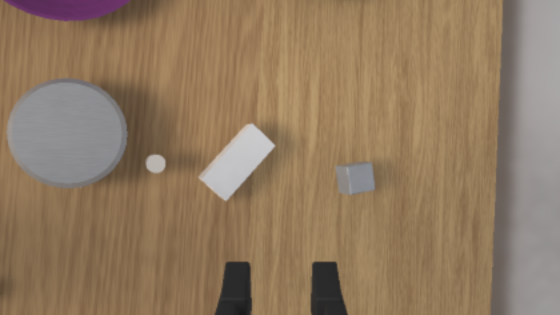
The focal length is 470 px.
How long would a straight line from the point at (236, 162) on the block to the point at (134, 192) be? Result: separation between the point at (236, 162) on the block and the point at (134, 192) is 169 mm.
169 mm.
